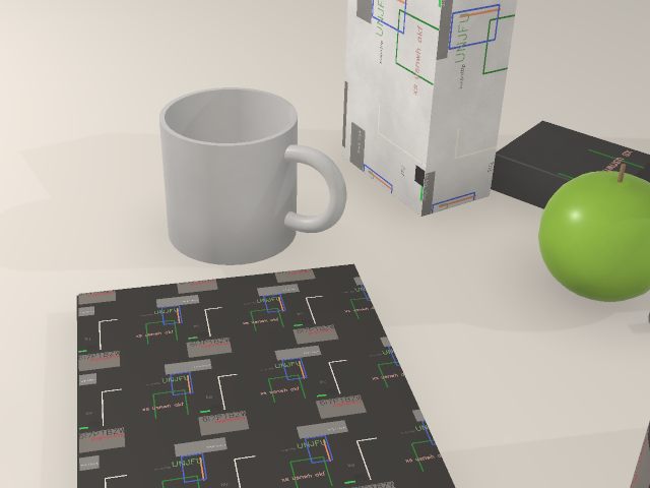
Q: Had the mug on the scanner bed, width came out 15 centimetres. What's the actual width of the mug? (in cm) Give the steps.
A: Actual size ≈ 15.0 cm (given)
No estimate is needed, so the answer is 15.0 cm.
